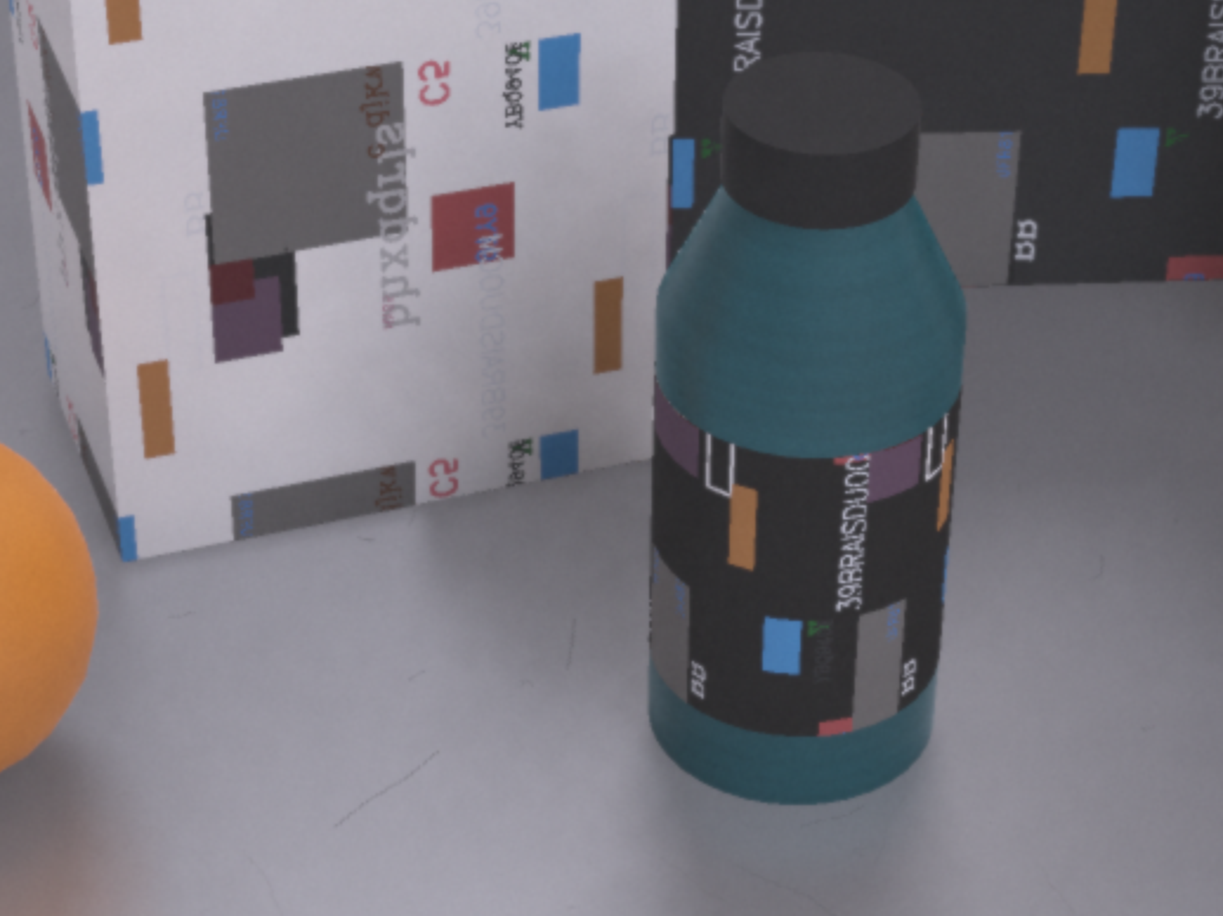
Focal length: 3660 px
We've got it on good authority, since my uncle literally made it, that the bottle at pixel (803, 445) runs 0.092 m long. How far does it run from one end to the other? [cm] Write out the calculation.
True size ~ 9.2 cm (as stated)
Answer: 9.2 cm
